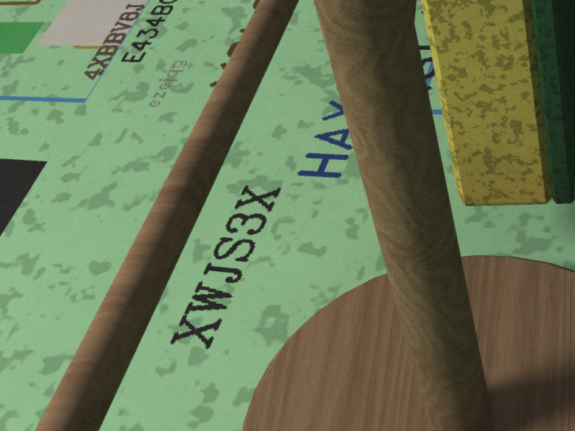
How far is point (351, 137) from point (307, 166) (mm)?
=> Around 186 millimetres
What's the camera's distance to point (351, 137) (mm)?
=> Around 234 millimetres
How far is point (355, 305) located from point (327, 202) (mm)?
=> Around 64 millimetres
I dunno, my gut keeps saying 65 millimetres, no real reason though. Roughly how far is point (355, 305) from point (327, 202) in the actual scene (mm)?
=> Around 64 millimetres
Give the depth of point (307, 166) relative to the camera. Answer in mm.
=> Around 420 millimetres
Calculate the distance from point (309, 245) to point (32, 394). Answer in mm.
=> Around 106 millimetres
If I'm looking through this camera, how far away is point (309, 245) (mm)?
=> Around 392 millimetres
